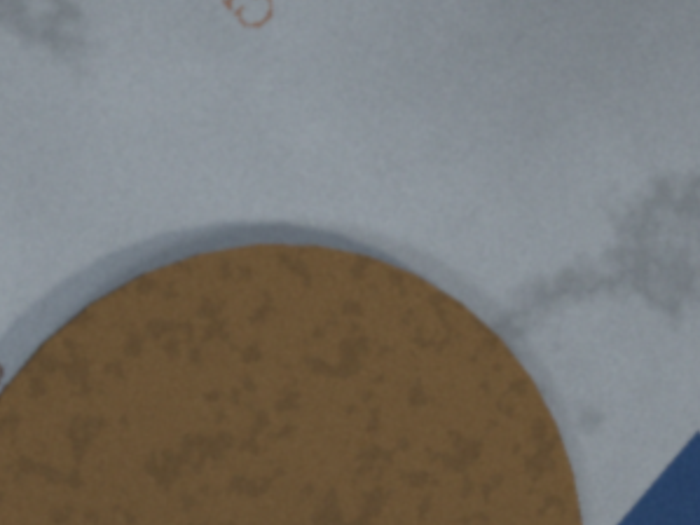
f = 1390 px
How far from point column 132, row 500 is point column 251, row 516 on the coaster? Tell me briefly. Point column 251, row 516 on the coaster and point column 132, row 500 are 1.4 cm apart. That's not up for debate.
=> Straight line: 1.4 cm.
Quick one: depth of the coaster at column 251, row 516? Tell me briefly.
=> 16.2 cm from the camera.
